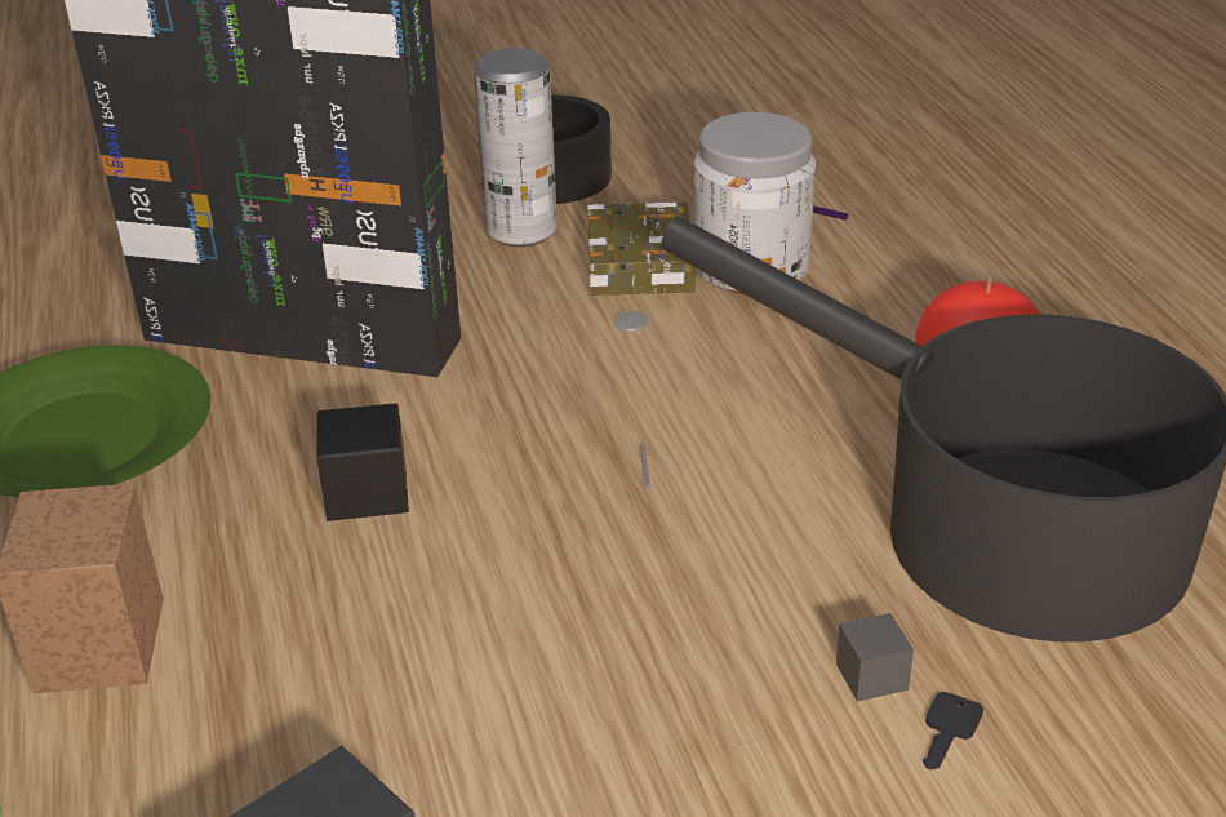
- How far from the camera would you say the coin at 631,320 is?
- 42 inches
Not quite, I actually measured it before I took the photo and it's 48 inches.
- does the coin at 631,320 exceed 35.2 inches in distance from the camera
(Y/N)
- Y
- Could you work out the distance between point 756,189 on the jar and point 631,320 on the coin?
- 5.5 inches
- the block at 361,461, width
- 2.2 inches
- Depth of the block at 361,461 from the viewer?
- 39.5 inches
